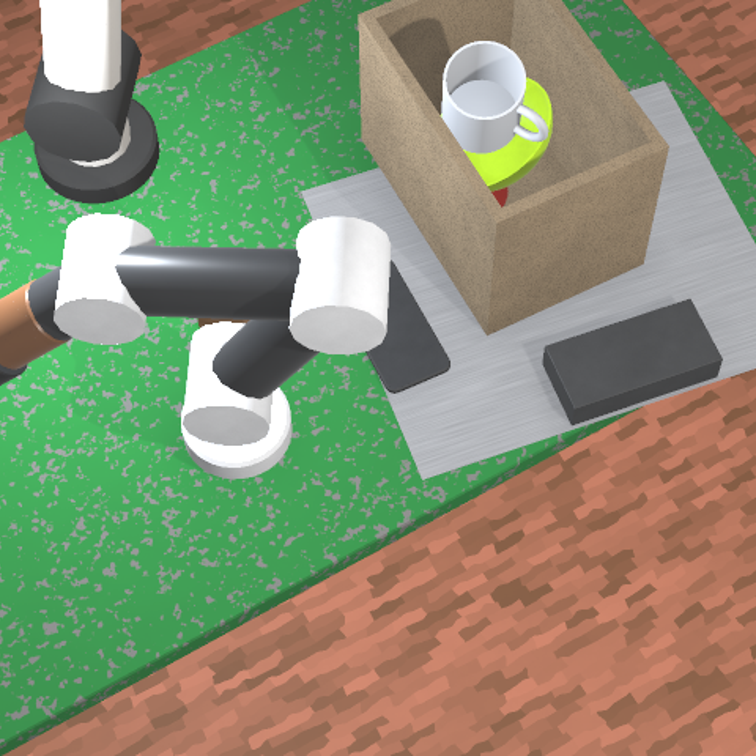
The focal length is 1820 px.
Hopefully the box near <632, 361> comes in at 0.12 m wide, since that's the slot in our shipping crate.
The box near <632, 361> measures 0.09 m across.
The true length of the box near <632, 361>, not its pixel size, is 0.18 m.
